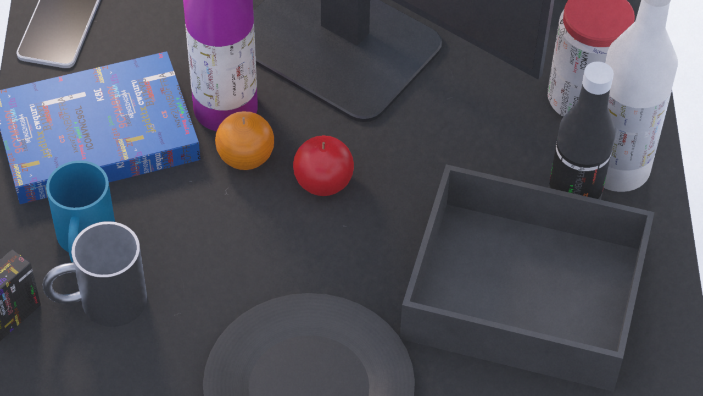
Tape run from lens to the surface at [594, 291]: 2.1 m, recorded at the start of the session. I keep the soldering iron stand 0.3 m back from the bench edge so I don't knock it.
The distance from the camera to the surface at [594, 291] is 2.1 m.
